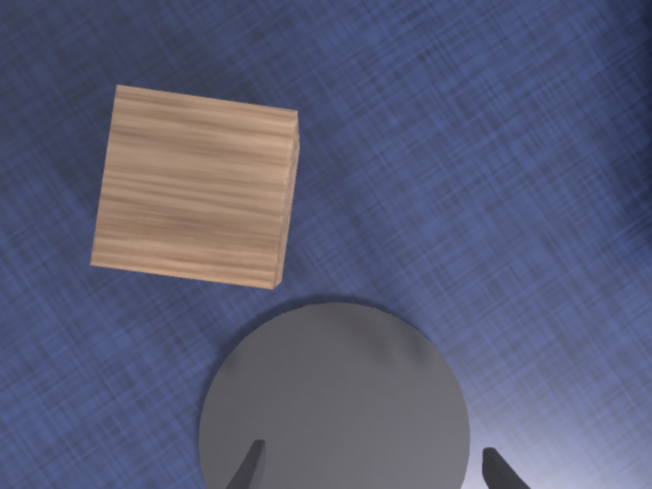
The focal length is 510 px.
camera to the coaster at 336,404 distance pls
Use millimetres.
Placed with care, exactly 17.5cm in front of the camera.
175 mm
